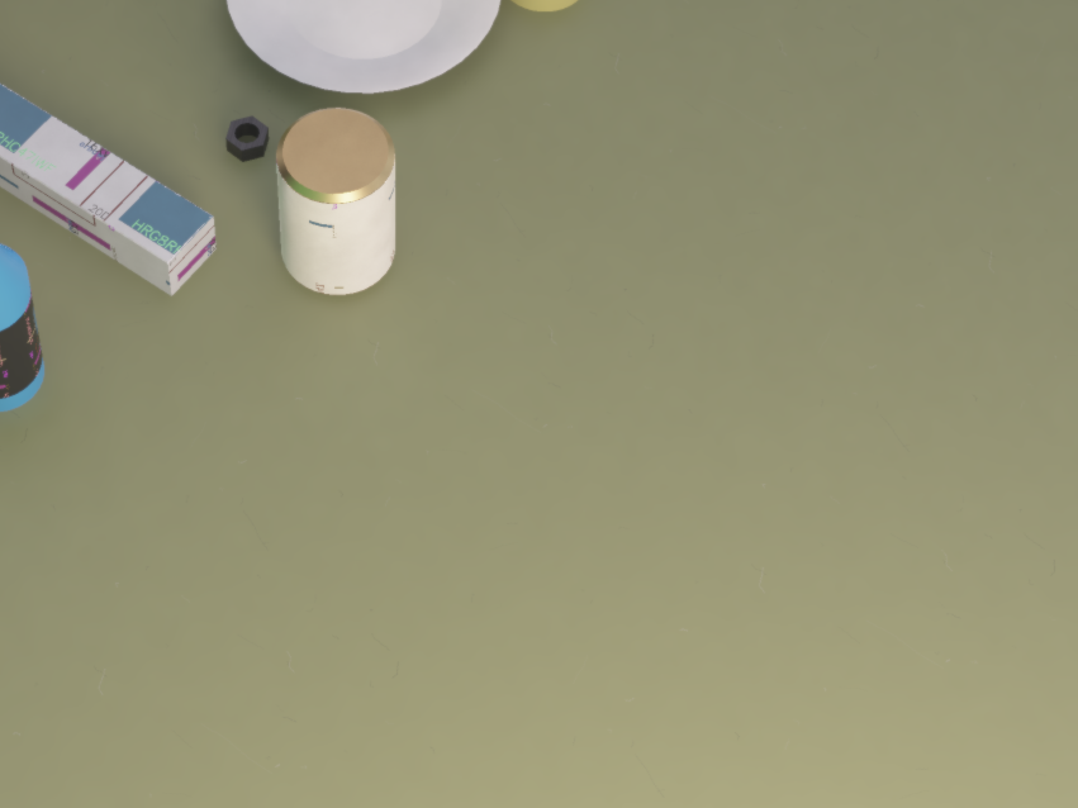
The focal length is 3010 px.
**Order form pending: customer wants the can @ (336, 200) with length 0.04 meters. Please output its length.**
Maybe 0.12 meters.

